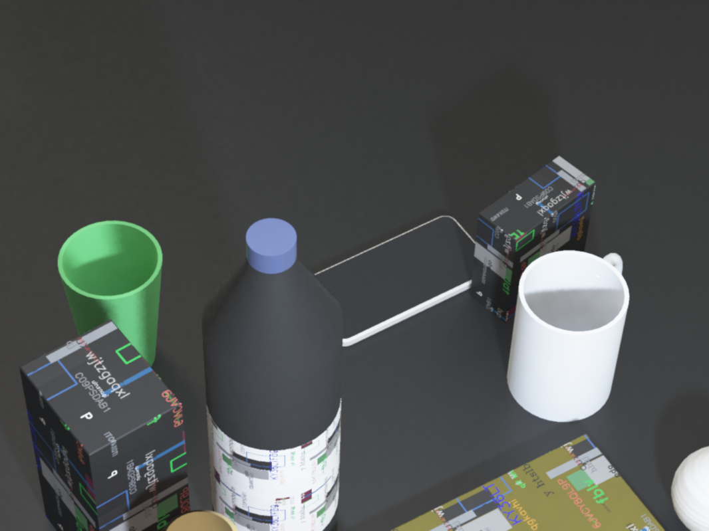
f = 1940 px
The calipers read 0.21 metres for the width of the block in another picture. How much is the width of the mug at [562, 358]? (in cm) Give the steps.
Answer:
Depth ≈ 139.9 cm
Opposite edges: (513, 327), (620, 342)
Span in the image = sqrt((620 - 513)^2 + (342 - 327)^2) = 108 px
Actual span = depth * span in the image / focal length = 139.9 * 108 / 1940 = 7.8 cm
